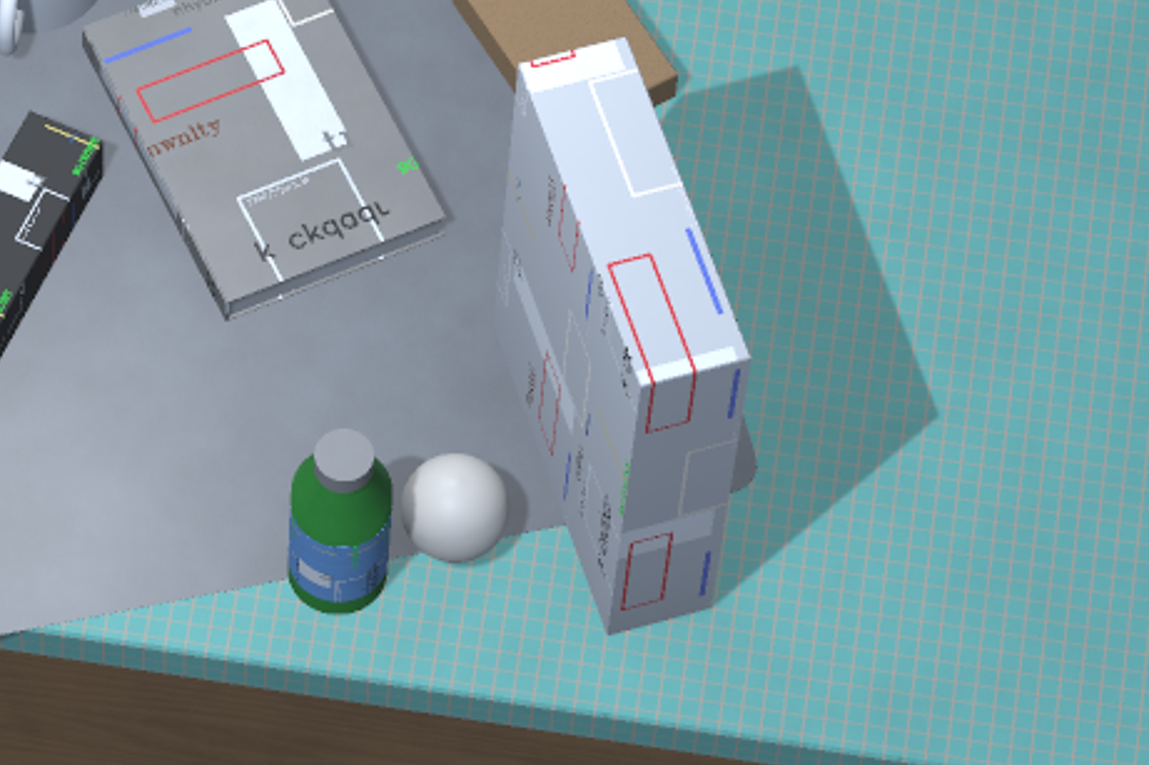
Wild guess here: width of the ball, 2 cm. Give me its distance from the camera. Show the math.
Real size ≈ 5.5 cm
Endpoints: (402, 508), (509, 508)
Size in pixels = 509 - 402 = 107 px
Focal length ≈ 6830 px
Depth = focal length × real size / size in pixels = 6830 × 5.5 / 107 = 351.1 cm
